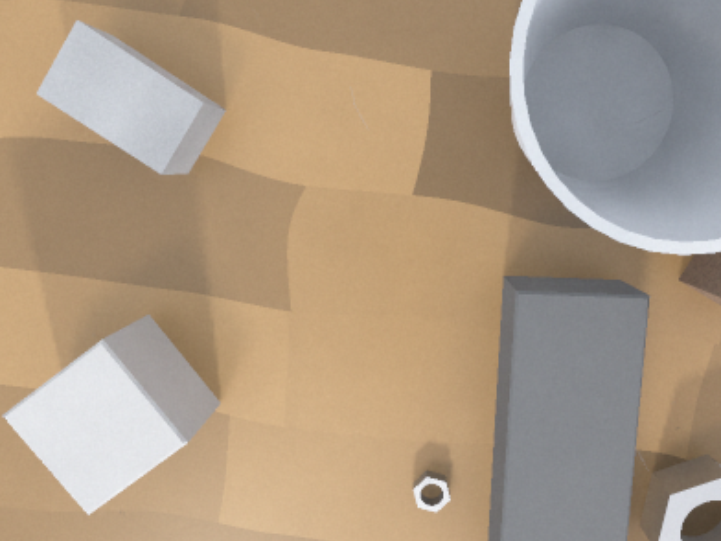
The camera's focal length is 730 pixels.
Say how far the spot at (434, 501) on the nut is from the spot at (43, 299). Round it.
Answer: Approximately 17 cm
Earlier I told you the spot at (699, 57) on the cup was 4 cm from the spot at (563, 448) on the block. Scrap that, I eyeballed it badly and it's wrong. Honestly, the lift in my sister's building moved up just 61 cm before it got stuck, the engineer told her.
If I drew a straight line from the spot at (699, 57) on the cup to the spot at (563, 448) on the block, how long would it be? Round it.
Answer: Approximately 13 cm
